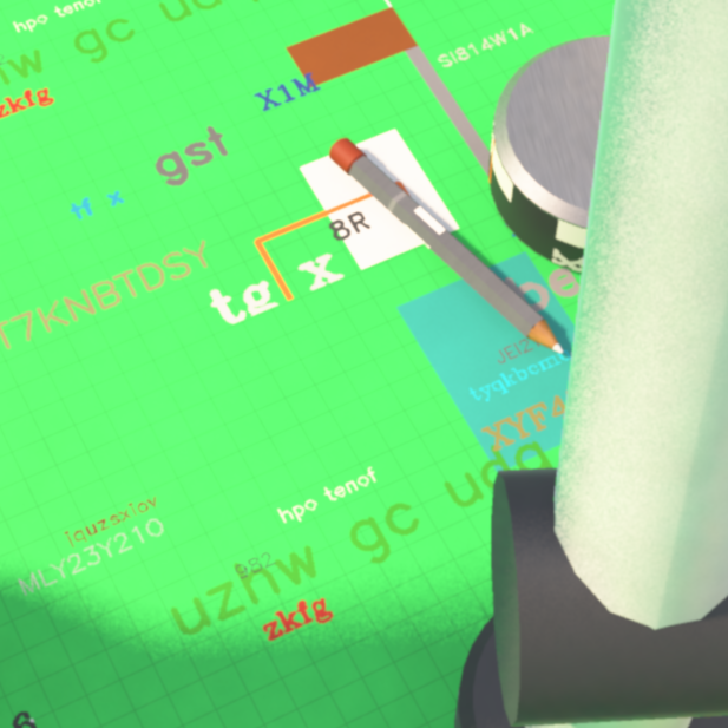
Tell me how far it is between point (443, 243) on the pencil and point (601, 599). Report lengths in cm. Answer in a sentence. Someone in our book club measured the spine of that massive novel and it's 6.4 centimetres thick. In the real scene, point (443, 243) on the pencil and point (601, 599) are separated by 23.3 centimetres, point to point.
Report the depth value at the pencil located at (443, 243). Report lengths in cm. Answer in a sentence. The pencil located at (443, 243) has a depth from the camera of 64.6 centimetres.
